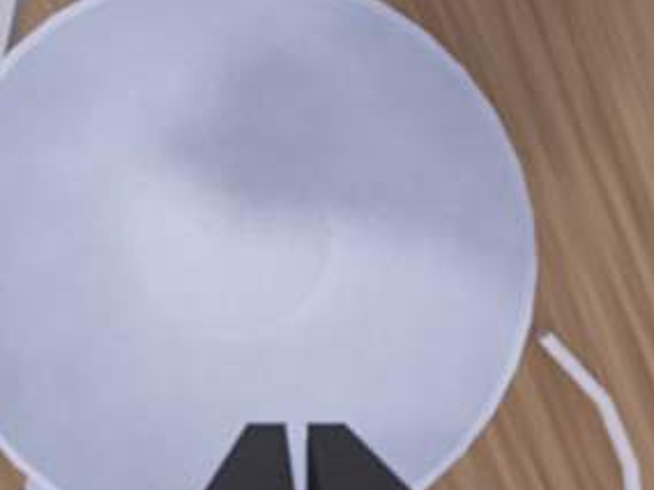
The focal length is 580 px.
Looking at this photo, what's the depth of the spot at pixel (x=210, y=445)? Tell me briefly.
Roughly 22.5 cm from the viewpoint.
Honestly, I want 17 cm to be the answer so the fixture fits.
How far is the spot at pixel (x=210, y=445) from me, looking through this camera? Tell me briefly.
Maybe 22.5 cm.
